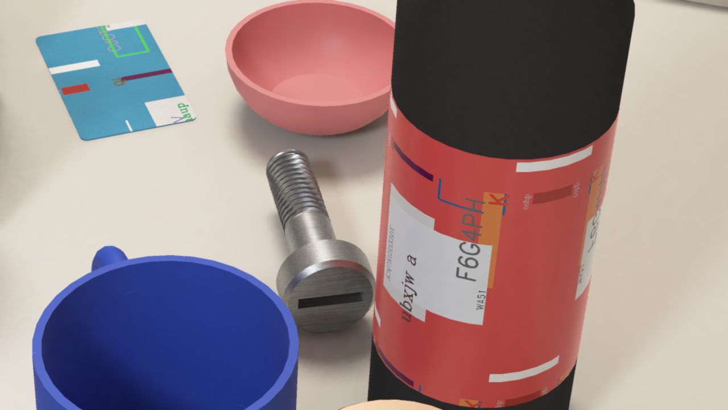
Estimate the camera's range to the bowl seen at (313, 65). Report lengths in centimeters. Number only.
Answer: 88.2
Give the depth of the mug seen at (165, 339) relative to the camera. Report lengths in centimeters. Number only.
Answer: 67.1
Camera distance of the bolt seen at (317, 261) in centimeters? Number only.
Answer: 72.6
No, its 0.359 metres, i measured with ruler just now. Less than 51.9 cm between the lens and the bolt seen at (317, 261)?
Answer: Yes.
